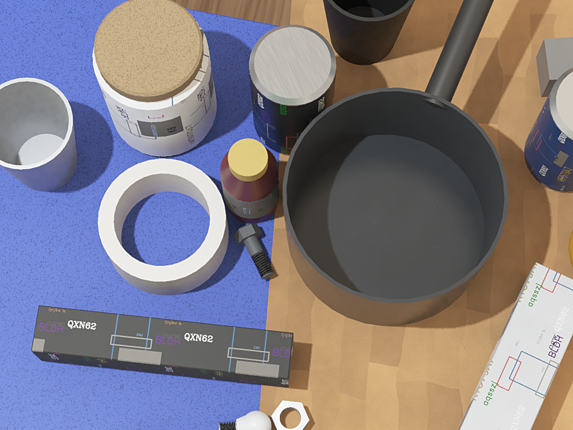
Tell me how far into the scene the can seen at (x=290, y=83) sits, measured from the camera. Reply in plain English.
That's 0.988 m.

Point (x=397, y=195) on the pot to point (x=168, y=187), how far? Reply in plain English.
~0.188 m

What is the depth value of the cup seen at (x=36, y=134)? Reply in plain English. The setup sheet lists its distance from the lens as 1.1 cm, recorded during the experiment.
That 1.1 cm doesn't fit this picture. I'd estimate 1.102 m.

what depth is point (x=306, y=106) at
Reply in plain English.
It's about 0.995 m away.

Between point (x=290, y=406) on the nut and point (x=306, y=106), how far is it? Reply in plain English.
approx 0.234 m

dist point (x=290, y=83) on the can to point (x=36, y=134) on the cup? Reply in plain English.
It's about 0.242 m.

